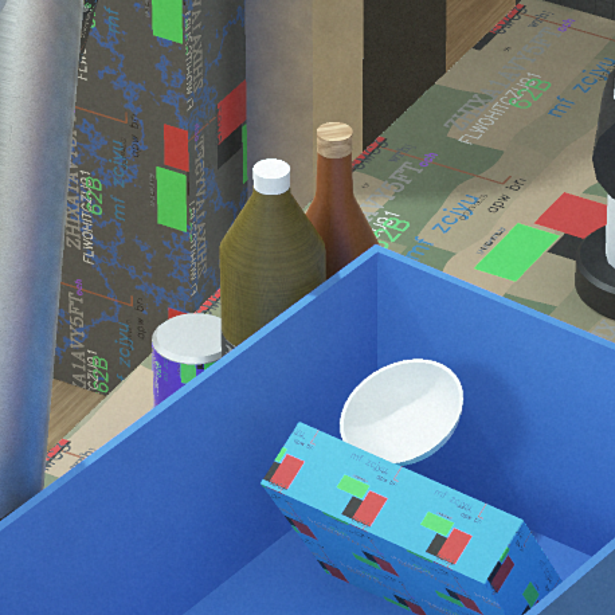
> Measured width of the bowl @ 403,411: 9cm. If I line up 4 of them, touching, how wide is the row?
It works out to 36cm.
